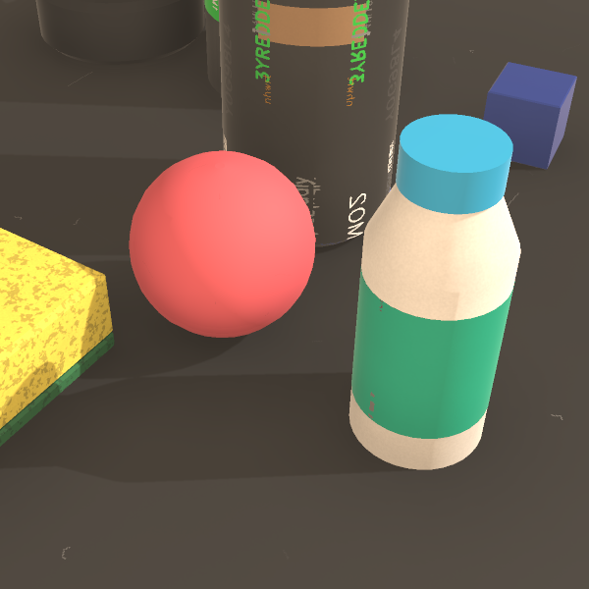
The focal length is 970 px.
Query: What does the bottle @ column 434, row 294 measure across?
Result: ~4.3cm.
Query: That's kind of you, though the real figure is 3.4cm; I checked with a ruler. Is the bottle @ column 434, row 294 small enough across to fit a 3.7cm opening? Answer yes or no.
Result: Yes.
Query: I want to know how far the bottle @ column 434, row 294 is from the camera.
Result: ~20.9cm.
